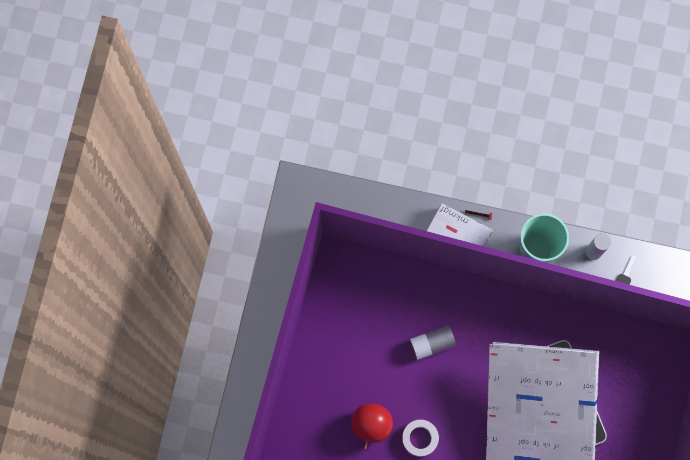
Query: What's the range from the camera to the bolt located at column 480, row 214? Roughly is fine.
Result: 8 feet
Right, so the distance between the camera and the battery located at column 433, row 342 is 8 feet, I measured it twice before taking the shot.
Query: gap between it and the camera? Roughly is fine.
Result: 8 feet
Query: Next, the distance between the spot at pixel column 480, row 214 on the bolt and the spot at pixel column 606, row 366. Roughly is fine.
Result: 1 foot
